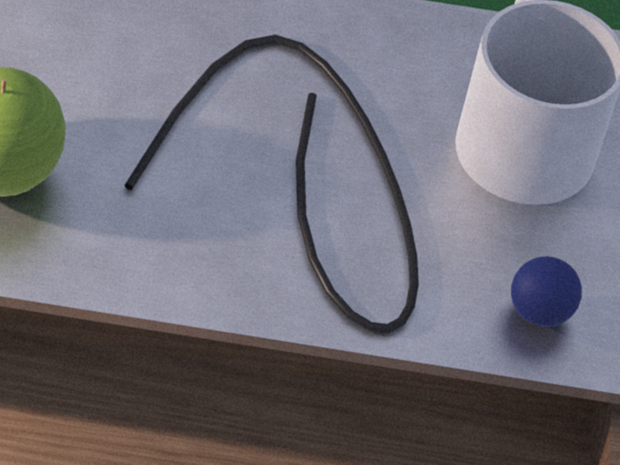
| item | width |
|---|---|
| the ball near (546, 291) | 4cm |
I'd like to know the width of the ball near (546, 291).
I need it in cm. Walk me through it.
Real size = 4.0 cm (as stated)
There's nothing to calculate: the width is 4.0 cm.
